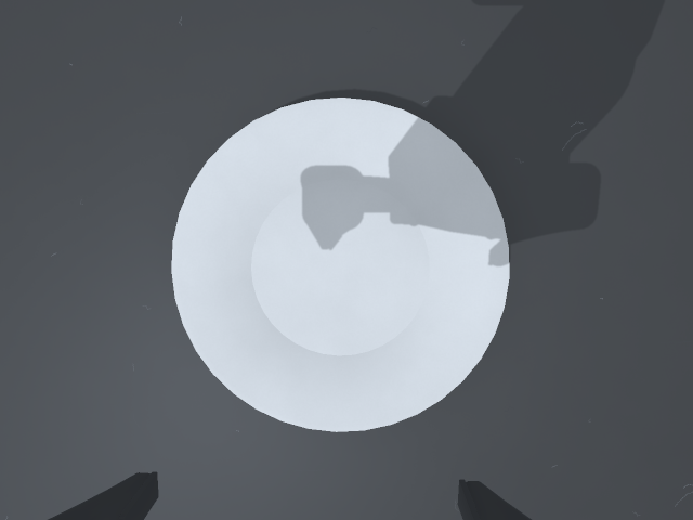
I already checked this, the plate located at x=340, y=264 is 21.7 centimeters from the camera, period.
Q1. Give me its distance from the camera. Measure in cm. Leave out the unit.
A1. 21.7

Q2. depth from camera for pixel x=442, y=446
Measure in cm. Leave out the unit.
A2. 23.5

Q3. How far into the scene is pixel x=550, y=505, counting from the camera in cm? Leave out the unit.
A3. 23.8

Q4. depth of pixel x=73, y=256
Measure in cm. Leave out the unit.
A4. 22.4

